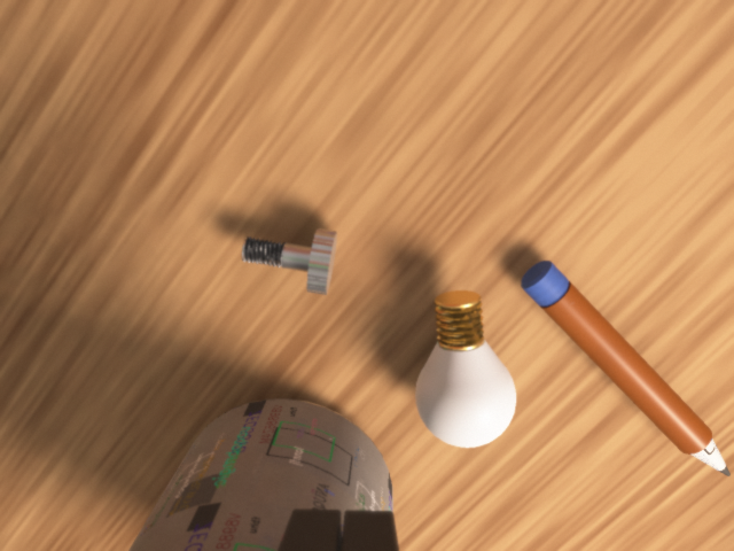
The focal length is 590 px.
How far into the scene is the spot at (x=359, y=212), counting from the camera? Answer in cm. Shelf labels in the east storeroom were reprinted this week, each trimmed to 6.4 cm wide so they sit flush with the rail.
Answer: roughly 18.1 cm
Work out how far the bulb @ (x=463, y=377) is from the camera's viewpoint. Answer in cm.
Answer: roughly 16.7 cm
